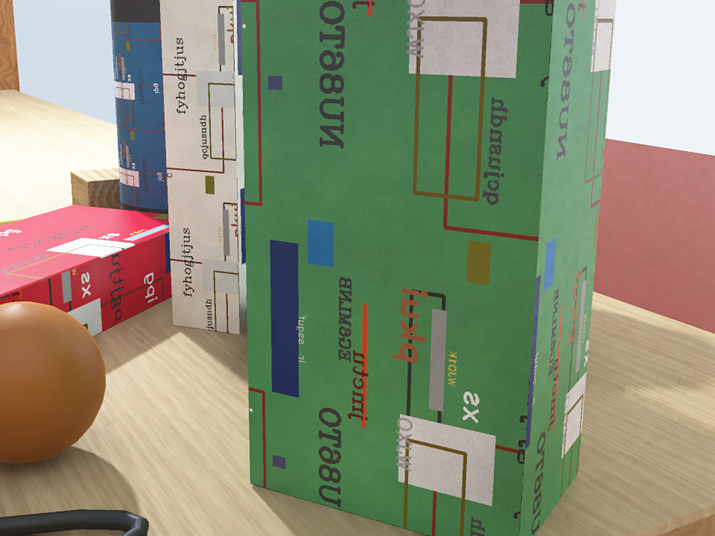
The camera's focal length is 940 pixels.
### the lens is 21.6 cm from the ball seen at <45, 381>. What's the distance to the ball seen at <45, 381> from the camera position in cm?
21.6 cm

